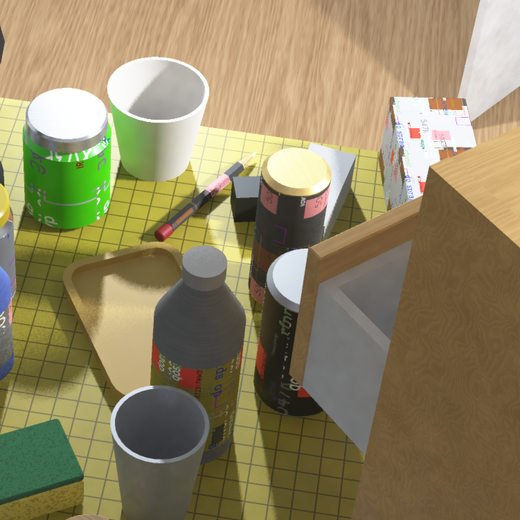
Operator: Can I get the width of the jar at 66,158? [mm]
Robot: 70 mm.
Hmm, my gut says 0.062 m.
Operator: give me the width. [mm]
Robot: 70 mm.
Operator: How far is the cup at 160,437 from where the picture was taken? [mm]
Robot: 1115 mm.
